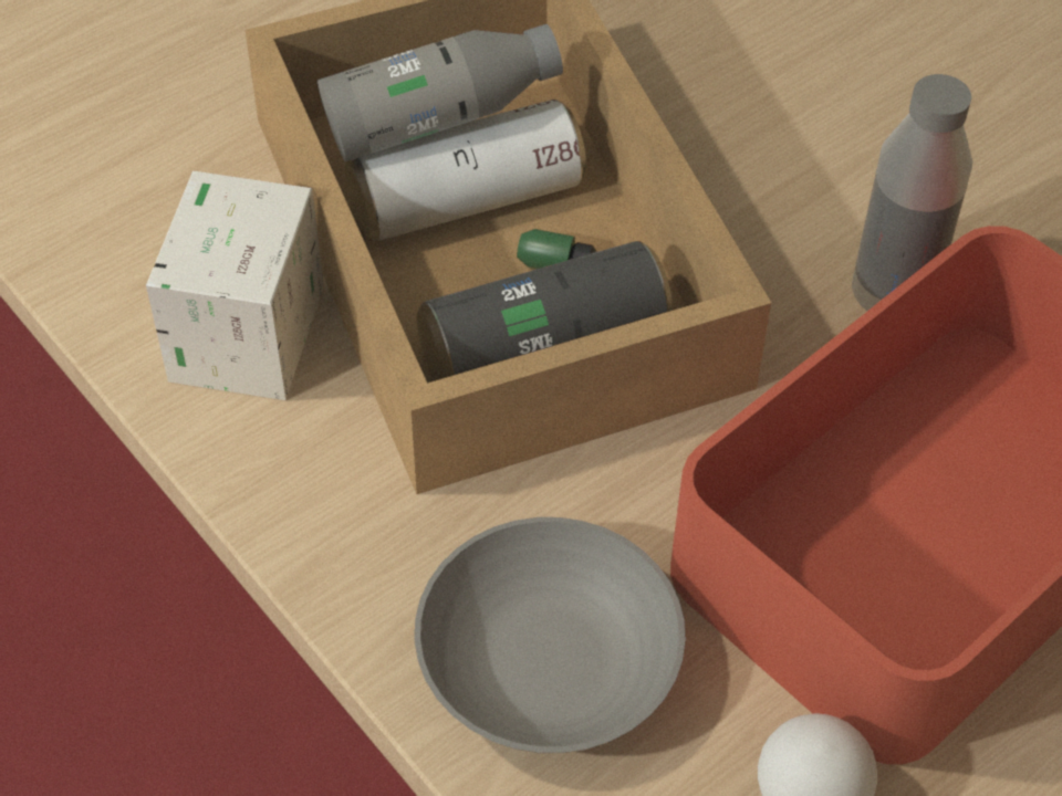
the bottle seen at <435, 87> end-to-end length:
13.8 centimetres.
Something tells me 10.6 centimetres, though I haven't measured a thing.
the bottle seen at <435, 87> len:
13.8 centimetres.
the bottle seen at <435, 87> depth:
106.8 centimetres.
